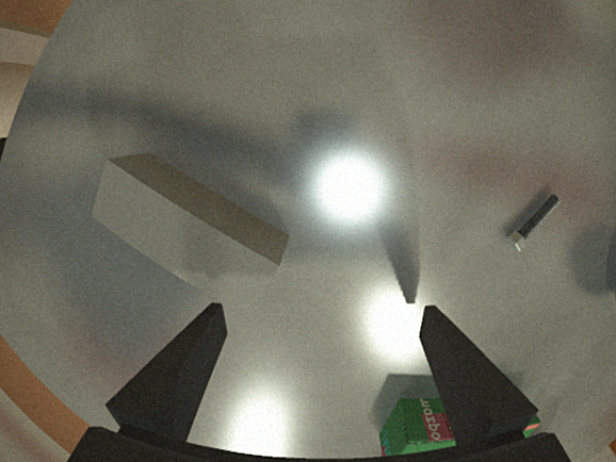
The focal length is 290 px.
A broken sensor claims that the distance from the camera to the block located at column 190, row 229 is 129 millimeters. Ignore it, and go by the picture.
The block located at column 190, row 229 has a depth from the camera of 90 millimeters.
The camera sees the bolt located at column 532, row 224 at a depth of 106 millimeters.
